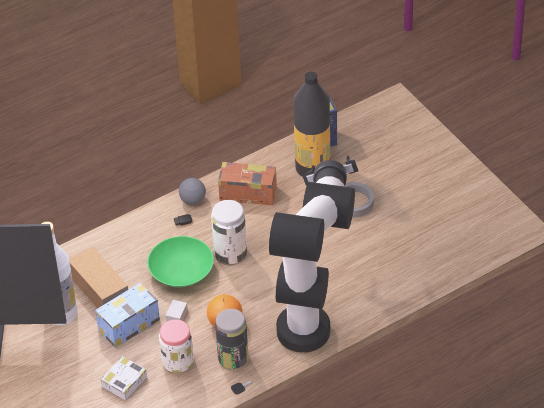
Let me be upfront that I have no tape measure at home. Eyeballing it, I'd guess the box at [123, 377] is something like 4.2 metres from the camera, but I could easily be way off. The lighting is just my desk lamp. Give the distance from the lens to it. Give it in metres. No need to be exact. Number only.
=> 4.3
